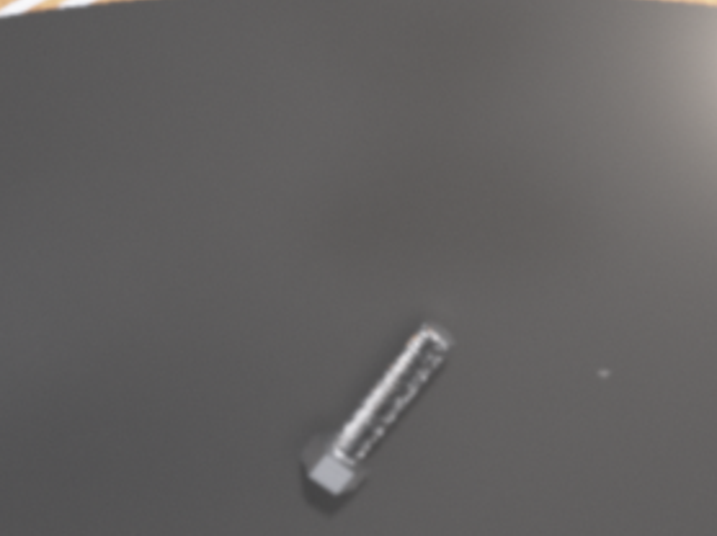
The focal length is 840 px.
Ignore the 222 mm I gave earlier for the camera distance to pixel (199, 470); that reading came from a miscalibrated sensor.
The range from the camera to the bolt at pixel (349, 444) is 174 mm.
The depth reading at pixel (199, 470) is 192 mm.
